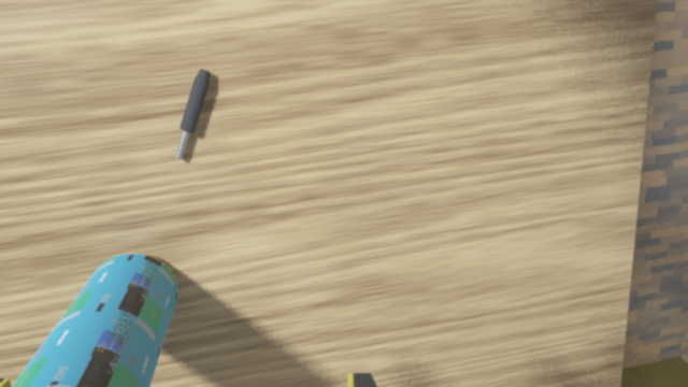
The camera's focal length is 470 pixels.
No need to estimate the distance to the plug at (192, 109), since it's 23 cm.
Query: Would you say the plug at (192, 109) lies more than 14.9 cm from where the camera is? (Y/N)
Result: Y
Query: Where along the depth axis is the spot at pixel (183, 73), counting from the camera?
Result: That's 23.2 cm.
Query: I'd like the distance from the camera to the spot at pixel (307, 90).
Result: 24.5 cm.
